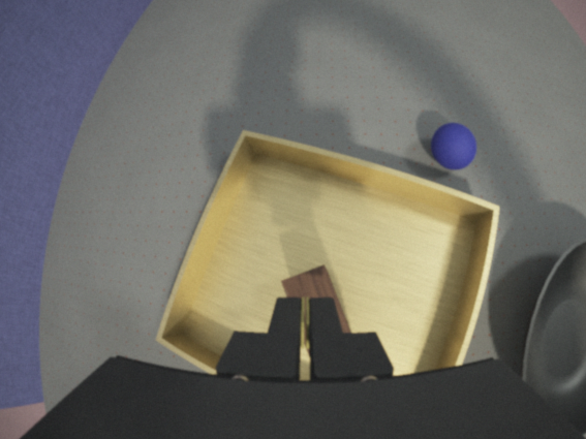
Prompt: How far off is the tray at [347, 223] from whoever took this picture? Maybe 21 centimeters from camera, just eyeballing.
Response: Approx. 21.3 centimeters

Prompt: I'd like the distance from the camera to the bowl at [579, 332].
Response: Approx. 14.3 centimeters

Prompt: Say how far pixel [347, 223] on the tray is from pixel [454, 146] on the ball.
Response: Approx. 10.4 centimeters

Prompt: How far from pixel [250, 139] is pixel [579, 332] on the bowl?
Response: Approx. 35.1 centimeters

